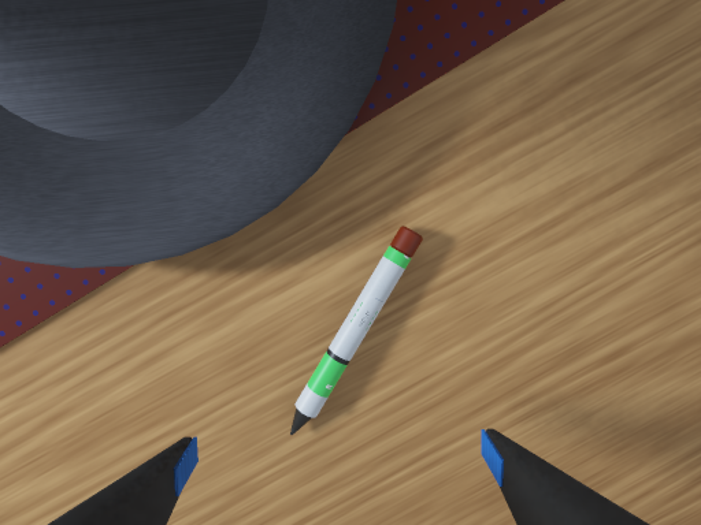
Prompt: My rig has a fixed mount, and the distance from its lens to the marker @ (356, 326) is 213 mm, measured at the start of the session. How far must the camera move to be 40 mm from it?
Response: 173 mm

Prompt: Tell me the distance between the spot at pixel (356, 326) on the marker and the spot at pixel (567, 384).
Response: 122 mm

